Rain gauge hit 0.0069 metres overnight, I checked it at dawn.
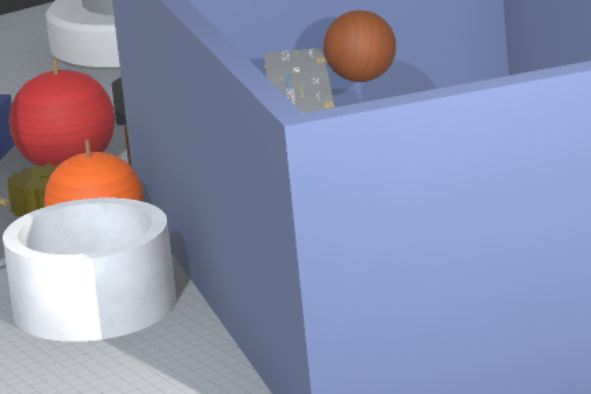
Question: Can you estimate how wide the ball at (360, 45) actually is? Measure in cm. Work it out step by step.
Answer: Distance from the camera ≈ 144.8 cm
Opposite edges: (324, 45), (396, 45)
Span in pixels = 396 - 324 = 72 px
Focal length ≈ 2470 px
True span = distance from the camera × span in pixels / focal length = 144.8 × 72 / 2470 = 4.2 cm
